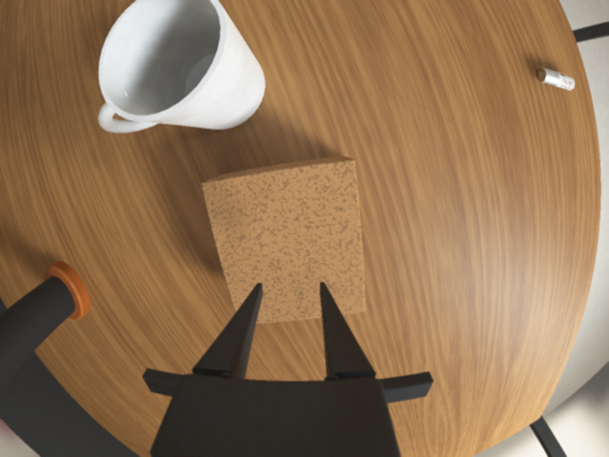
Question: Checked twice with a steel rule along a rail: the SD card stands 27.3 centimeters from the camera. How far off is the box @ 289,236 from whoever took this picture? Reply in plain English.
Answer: Roughly 18.4 centimeters from the viewpoint.

